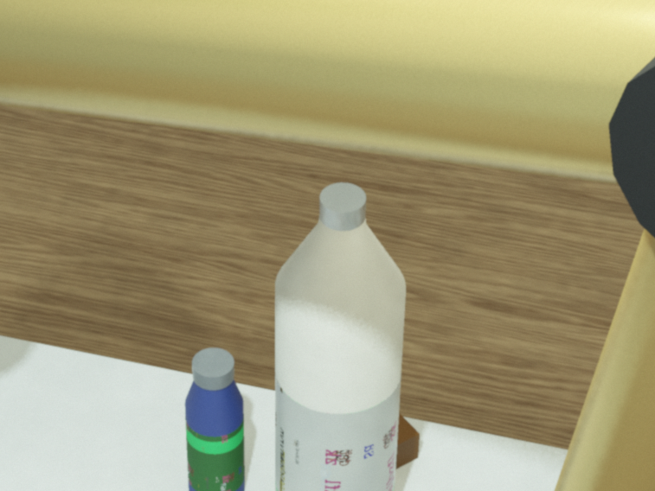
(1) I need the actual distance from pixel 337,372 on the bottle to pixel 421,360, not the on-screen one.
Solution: 1.476 m
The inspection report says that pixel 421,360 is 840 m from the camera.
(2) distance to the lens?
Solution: That 840 m doesn't fit this picture. I'd estimate 2.832 m.
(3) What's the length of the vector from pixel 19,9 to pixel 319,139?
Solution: 0.194 m
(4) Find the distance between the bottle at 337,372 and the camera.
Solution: 1.363 m
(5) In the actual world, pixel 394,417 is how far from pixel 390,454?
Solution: 0.035 m
